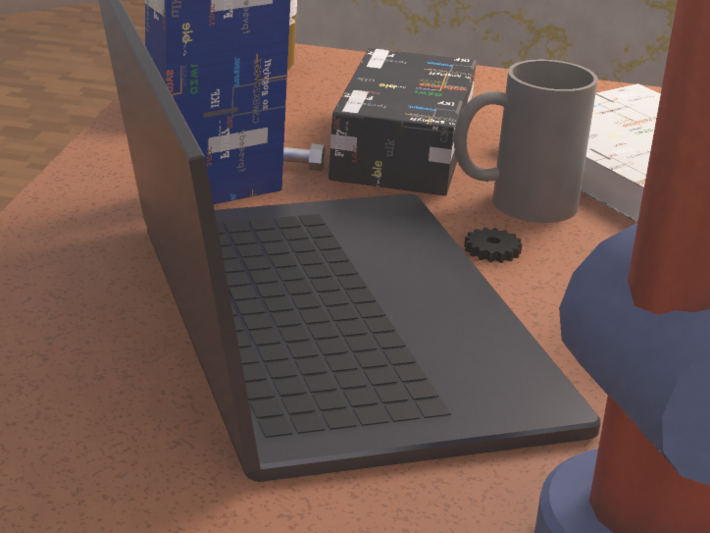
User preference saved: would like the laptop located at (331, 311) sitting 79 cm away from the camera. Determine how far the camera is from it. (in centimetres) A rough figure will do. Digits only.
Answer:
90
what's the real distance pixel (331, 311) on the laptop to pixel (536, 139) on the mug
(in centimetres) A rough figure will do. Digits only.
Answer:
24
